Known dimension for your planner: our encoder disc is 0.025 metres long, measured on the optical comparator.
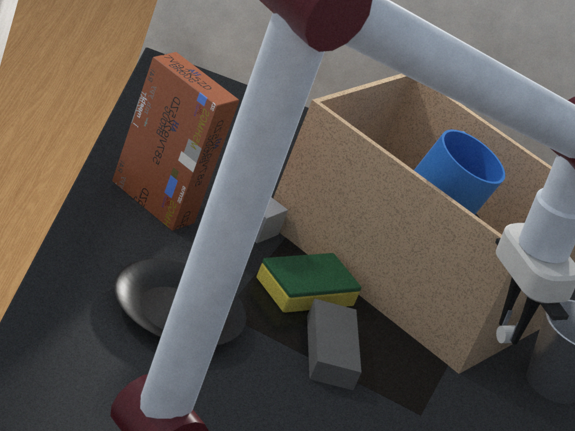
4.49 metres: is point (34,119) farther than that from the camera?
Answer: No
